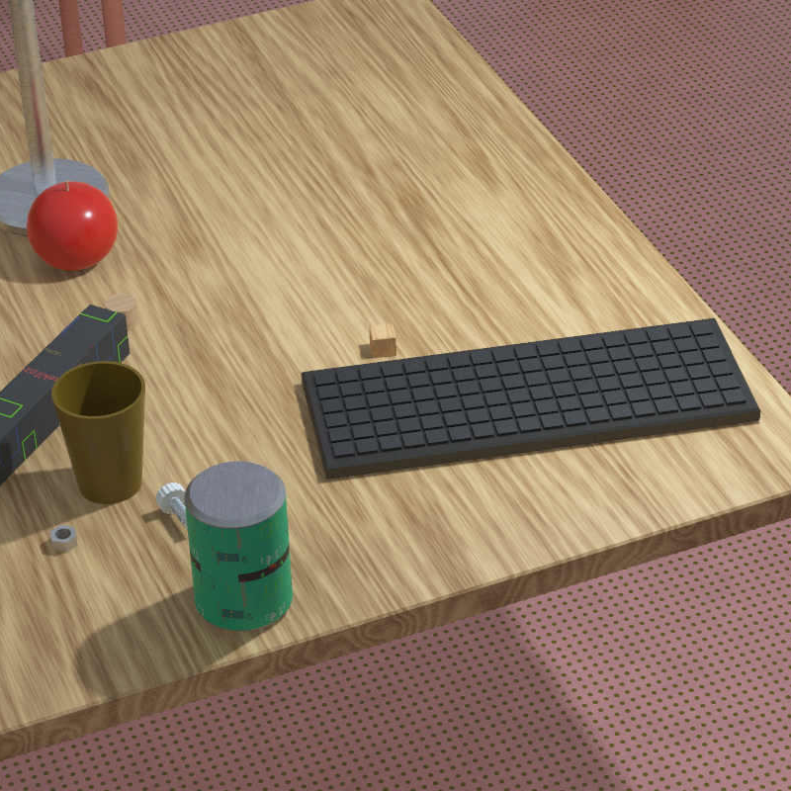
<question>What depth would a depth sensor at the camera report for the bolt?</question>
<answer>1.91 m</answer>
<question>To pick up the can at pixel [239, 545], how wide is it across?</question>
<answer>0.07 m</answer>
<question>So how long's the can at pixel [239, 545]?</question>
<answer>0.13 m</answer>
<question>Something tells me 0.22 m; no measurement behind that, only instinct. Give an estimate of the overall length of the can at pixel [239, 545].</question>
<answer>0.13 m</answer>
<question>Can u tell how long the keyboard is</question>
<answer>0.36 m</answer>
